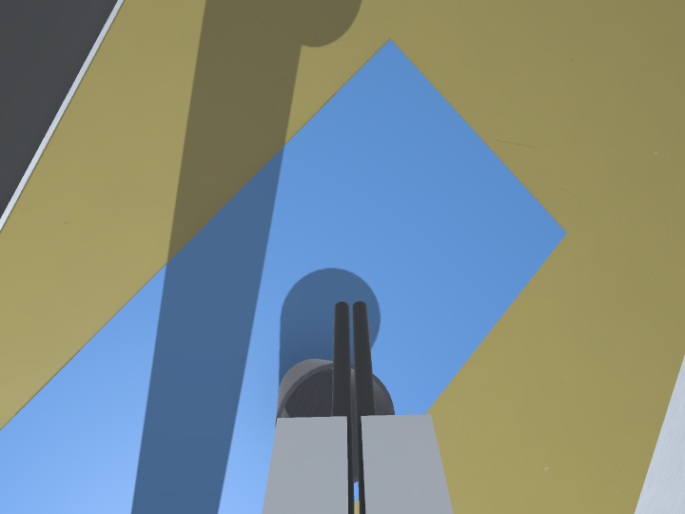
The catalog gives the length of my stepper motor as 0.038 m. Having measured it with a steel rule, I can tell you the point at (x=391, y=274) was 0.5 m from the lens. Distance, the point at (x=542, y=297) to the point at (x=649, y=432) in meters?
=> 0.227
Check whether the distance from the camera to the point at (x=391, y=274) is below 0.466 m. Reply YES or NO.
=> NO
